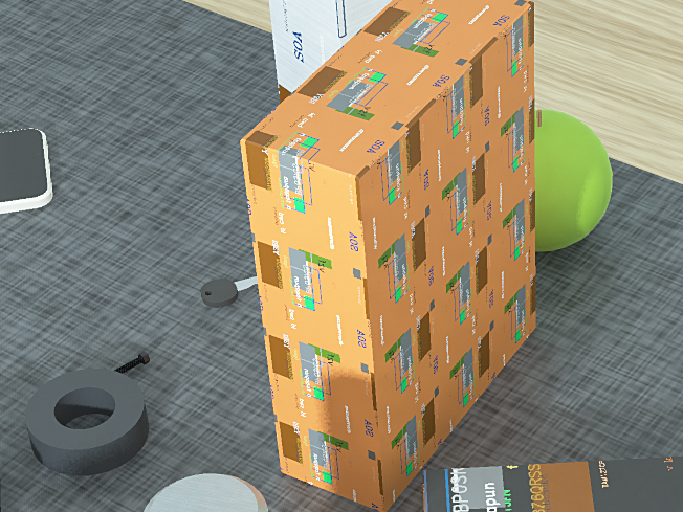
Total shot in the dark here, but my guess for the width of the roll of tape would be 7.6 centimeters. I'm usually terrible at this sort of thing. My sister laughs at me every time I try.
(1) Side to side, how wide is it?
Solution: 6.1 centimeters
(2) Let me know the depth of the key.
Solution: 115 centimeters
